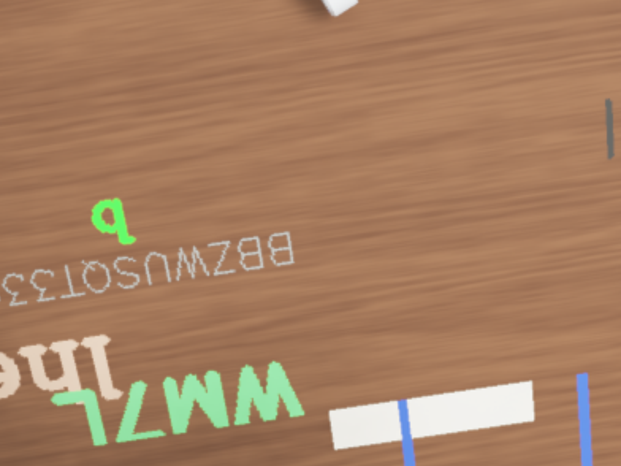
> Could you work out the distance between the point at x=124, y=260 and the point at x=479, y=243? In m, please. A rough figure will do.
0.1
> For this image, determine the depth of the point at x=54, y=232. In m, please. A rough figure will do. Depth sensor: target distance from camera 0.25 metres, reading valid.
0.25
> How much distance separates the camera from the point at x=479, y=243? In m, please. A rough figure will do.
0.26
